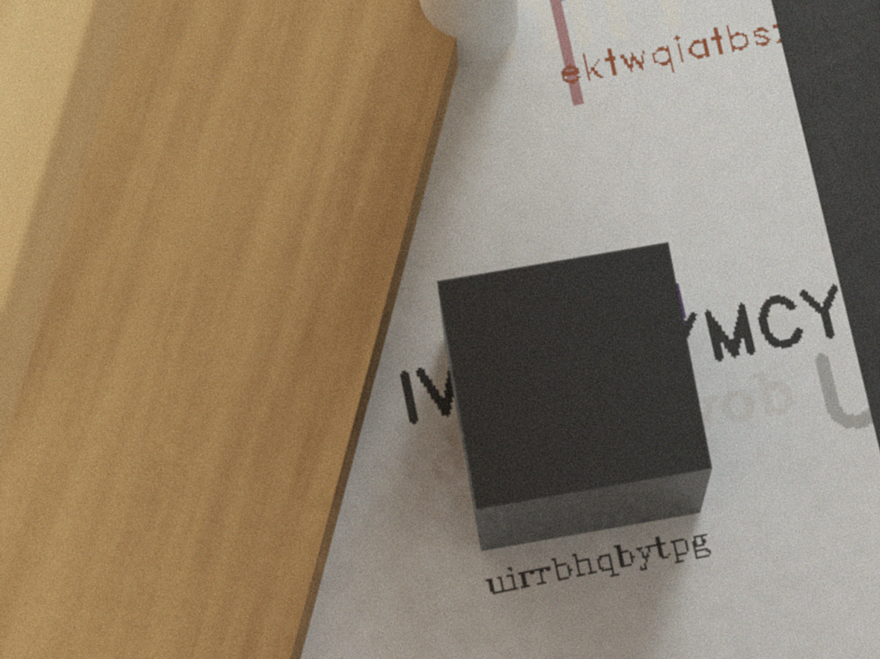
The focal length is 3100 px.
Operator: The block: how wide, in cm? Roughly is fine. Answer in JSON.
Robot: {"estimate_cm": 4}
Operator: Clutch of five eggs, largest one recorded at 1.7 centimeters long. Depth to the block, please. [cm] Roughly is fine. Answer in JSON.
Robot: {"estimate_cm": 48}
